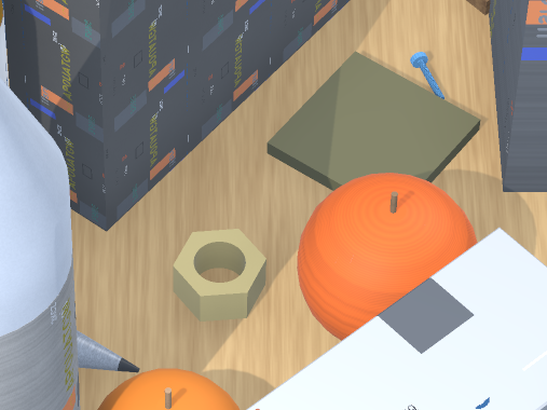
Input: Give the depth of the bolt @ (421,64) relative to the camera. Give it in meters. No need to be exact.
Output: The camera is 1.25 m from the bolt @ (421,64).
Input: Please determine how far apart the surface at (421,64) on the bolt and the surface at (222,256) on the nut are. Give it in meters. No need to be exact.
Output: I'd say 0.13 m.
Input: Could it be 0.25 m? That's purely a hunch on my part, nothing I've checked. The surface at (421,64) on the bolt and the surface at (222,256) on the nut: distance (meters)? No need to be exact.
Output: I'd say 0.13 m.
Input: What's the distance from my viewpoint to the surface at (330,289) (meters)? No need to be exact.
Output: Approximately 1.12 m.
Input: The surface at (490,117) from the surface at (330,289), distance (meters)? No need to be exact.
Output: 0.15 m or so.
